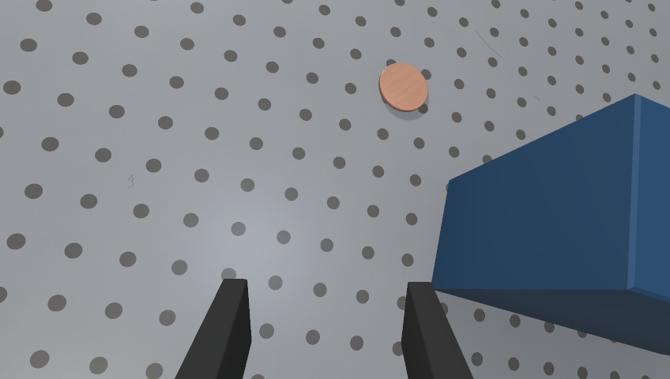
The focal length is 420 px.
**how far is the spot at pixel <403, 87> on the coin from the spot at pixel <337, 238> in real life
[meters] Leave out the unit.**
0.068

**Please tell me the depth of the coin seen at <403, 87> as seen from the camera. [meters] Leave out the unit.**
0.172

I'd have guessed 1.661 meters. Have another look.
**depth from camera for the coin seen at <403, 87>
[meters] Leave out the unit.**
0.172

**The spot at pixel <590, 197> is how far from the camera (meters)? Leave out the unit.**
0.097

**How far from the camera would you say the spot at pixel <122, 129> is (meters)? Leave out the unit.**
0.142

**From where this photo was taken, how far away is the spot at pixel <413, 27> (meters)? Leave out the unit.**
0.183

